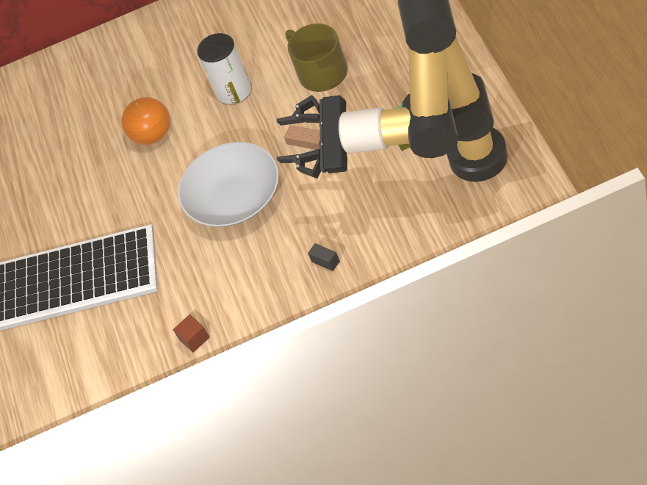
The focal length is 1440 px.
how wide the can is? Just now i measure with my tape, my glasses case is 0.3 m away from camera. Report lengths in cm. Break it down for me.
Distance ≈ 247.7 cm
Opposite edges: (207, 76), (241, 61)
Apparent size = √((241 − 207)² + (76 − 61)²) = 37 px
Actual size = distance × apparent size ÷ focal length = 247.7 × 37 ÷ 1440 = 6.4 cm
